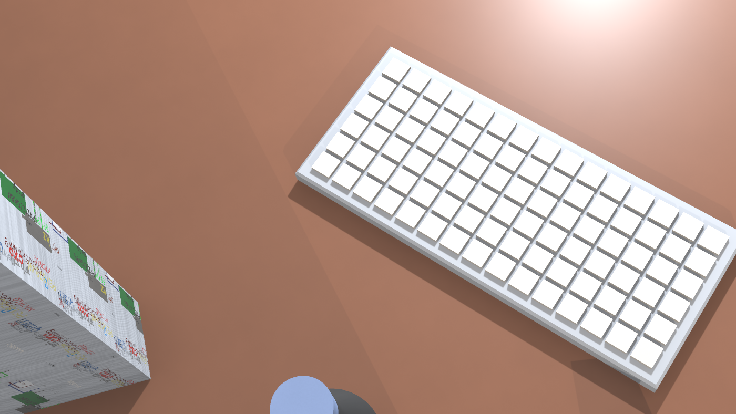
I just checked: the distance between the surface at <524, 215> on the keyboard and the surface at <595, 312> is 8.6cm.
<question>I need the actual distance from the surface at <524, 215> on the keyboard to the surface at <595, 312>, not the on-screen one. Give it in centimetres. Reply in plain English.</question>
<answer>Straight line: 8.6 centimetres.</answer>
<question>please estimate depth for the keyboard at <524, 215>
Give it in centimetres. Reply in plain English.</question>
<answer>Depth: 72.5 centimetres.</answer>
